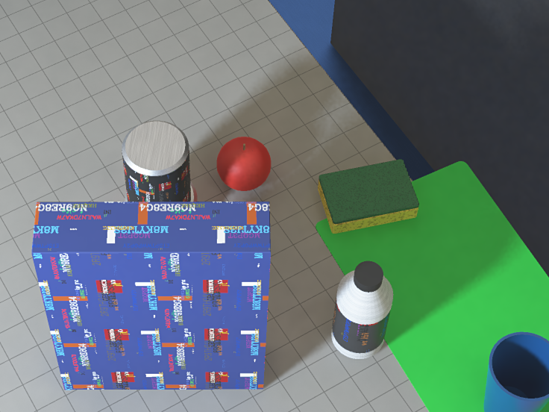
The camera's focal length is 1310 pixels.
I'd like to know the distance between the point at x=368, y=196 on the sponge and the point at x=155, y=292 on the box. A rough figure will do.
0.4 metres
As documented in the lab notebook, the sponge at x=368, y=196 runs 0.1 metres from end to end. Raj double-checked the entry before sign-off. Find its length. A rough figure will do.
0.1 metres
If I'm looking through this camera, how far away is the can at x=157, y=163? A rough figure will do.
1.3 metres
